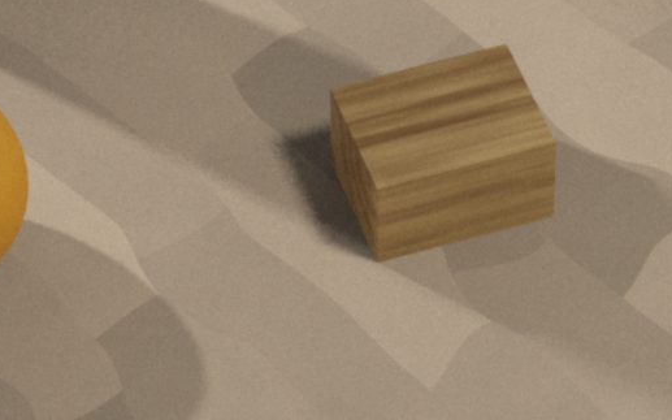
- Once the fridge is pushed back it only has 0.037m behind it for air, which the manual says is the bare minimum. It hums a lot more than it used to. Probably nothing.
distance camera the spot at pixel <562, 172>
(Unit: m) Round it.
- It's about 1.9m away.
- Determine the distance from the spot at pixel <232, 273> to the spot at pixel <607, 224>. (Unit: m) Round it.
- Roughly 0.1m in a straight line.
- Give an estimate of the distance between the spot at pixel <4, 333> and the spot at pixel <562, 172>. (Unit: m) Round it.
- Close to 0.2m.
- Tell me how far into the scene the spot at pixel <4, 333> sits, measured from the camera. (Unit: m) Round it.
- It's roughly 1.8m from the lens.
